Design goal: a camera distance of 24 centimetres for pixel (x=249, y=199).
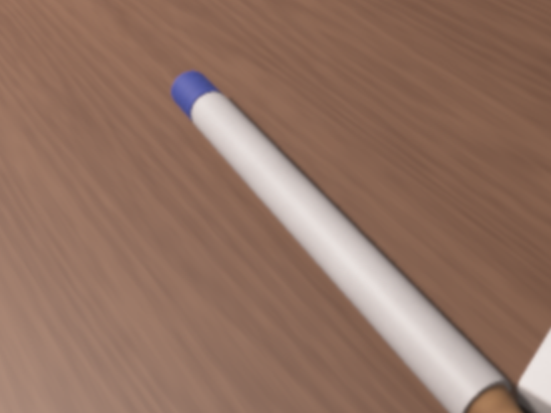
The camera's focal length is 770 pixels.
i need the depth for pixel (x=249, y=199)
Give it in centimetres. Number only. 18.6
